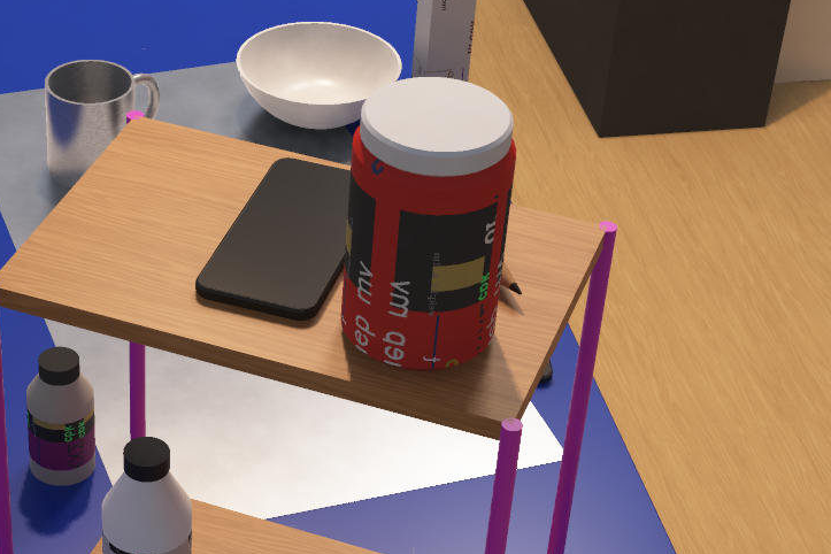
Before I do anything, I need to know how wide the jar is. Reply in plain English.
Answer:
The width of the jar is 8.5 cm.
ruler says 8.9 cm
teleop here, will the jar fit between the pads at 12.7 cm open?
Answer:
yes
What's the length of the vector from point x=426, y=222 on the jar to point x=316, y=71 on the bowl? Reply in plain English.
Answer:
Taking depth into account, point x=426, y=222 on the jar and point x=316, y=71 on the bowl are 102.8 cm apart.
